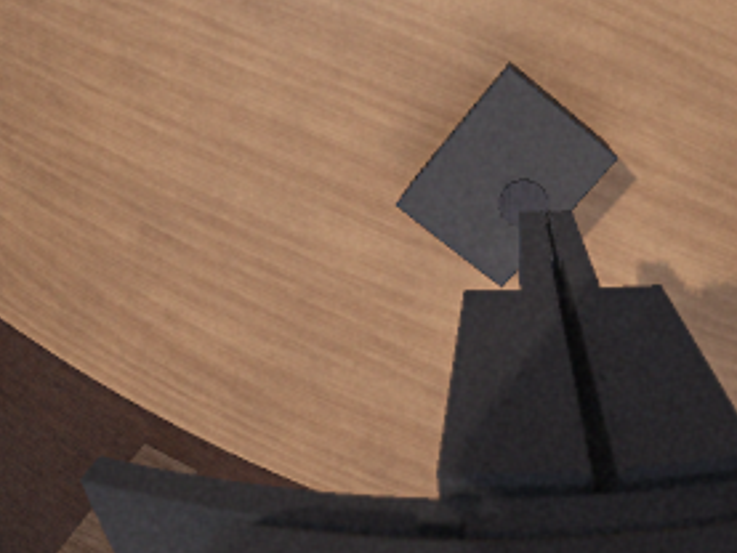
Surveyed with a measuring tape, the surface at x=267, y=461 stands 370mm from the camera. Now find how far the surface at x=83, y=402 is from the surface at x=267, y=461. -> 1277mm.
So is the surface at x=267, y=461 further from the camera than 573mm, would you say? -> No.
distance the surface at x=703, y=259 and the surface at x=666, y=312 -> 216mm.
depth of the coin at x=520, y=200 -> 231mm.
